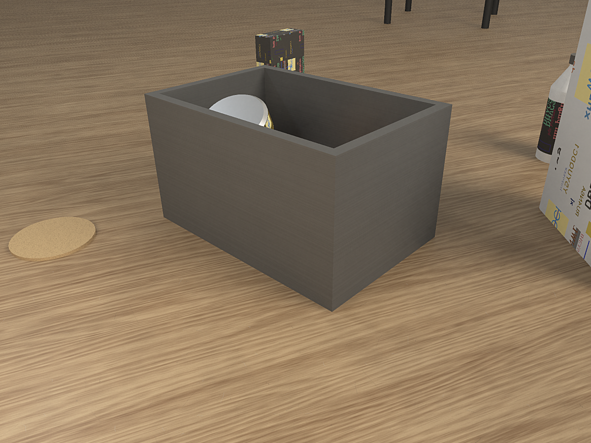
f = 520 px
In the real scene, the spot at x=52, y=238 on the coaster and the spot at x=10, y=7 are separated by 270.5 centimetres, point to point.
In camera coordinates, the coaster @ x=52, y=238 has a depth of 65.9 centimetres.
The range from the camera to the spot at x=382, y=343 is 49 centimetres.
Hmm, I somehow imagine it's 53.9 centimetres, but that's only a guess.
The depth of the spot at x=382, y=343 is 49 centimetres.
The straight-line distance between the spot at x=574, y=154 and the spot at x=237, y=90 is 43.5 centimetres.
